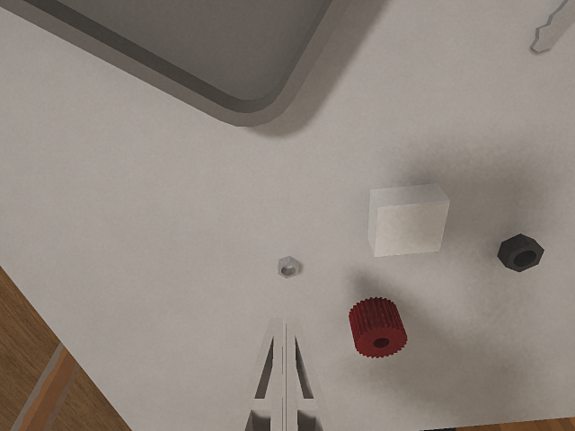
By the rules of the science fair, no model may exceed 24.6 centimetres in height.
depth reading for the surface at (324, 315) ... 20.4 centimetres.
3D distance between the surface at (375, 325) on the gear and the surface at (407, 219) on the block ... 6.6 centimetres.
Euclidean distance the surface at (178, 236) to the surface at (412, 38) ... 12.7 centimetres.
